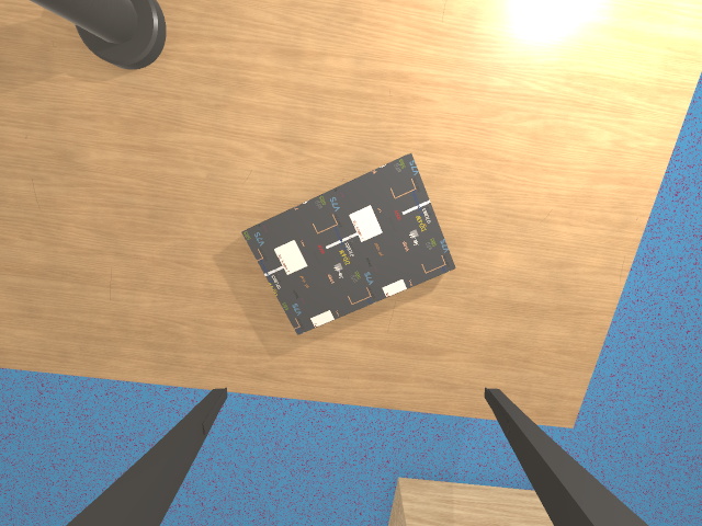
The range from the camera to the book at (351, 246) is 16.4 in.
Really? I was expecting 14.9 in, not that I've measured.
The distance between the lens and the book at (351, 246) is 16.4 in.
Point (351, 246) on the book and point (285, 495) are 54.1 in apart.
